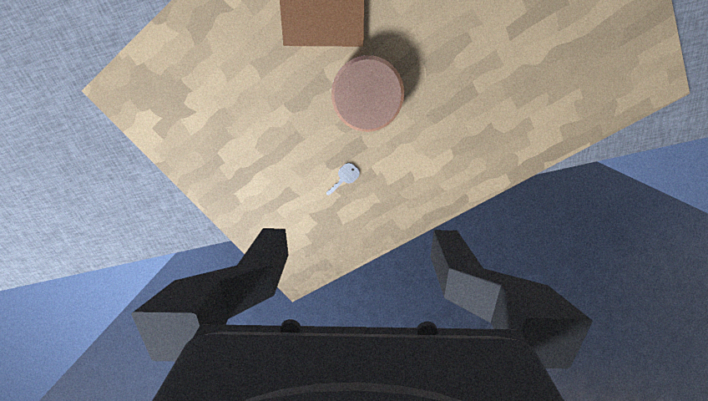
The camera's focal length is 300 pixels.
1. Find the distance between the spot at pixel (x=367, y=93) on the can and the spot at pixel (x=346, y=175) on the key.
Around 122 mm
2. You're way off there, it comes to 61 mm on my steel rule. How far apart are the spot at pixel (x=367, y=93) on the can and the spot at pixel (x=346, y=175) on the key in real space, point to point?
61 mm
